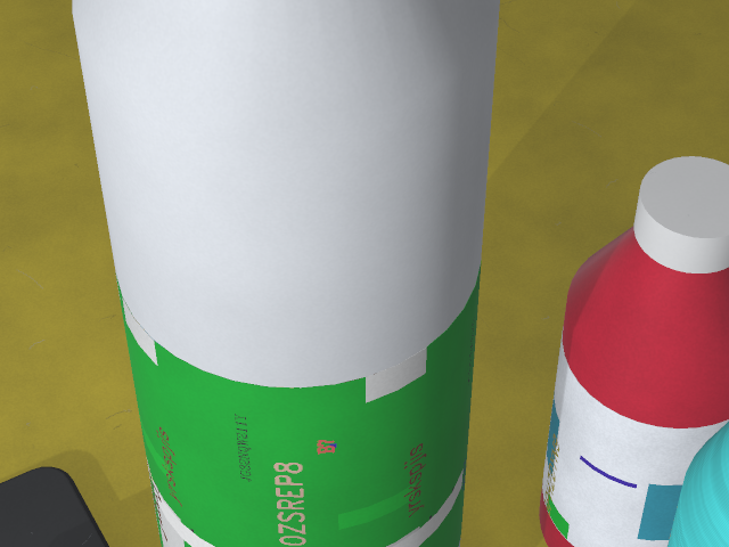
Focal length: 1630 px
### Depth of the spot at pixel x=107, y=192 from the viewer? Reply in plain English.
About 35.4 centimeters.

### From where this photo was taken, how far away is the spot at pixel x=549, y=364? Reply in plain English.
56.9 centimeters, roughly.

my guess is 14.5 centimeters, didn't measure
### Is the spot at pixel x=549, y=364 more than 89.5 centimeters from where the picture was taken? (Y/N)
N

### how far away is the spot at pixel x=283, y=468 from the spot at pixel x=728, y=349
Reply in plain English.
Around 12.5 centimeters, point to point.

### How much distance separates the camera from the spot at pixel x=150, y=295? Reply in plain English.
Estimated at 36.1 centimeters.

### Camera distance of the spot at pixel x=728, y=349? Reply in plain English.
Estimated at 42.9 centimeters.

